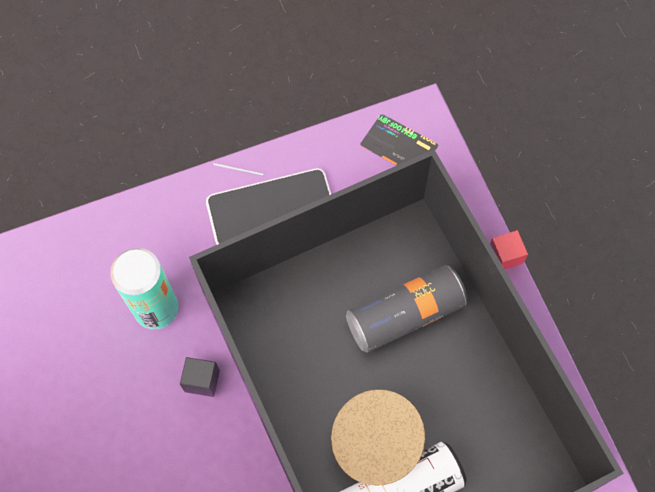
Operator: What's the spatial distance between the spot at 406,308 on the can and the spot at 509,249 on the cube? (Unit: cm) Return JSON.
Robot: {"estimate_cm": 15}
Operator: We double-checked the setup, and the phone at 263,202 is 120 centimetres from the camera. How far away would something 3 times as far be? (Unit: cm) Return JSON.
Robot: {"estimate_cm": 360}
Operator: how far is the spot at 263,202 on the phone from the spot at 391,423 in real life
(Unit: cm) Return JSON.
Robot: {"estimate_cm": 32.4}
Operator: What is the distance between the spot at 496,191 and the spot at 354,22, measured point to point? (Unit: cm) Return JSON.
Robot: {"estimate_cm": 55.4}
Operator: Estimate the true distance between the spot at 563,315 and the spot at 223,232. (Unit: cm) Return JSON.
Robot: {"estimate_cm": 111.9}
